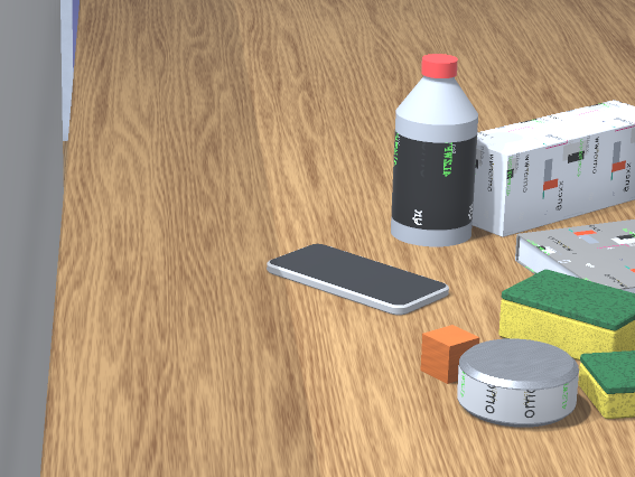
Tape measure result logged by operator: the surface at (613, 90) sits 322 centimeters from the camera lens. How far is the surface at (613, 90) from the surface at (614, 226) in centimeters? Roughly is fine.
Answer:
70
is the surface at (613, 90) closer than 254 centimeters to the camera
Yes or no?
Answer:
no
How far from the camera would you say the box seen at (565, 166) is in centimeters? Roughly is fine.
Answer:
264
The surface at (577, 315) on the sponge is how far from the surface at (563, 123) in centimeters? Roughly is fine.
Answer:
50
